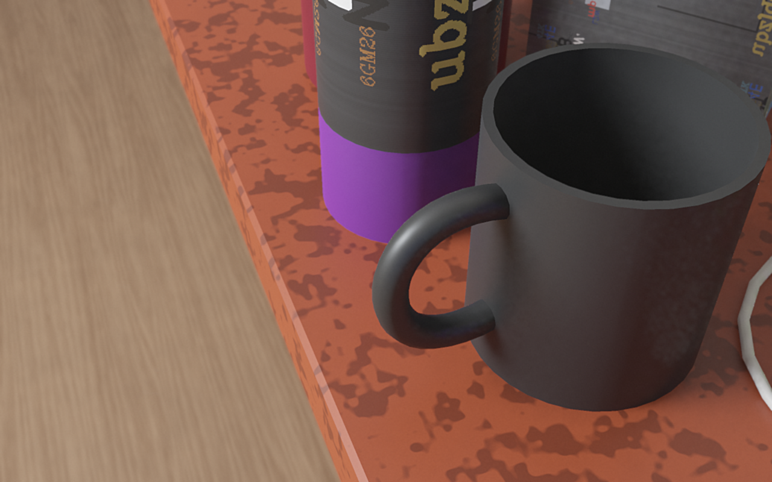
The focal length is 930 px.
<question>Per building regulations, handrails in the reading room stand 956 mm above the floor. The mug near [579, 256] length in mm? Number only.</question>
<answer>107</answer>
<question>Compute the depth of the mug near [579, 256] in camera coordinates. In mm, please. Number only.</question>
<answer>234</answer>
